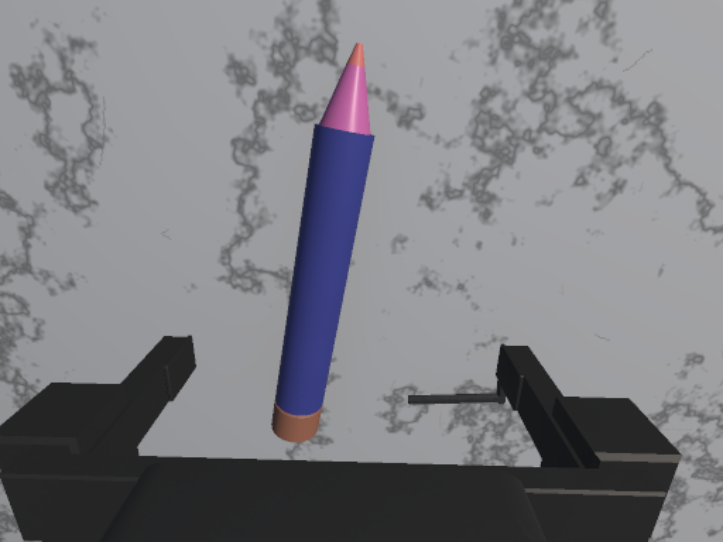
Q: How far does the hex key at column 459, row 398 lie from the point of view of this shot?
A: 15 centimeters
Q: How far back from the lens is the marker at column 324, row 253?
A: 12 centimeters
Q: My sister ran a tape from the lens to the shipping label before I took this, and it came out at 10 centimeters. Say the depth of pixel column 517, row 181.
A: 13 centimeters
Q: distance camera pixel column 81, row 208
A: 13 centimeters
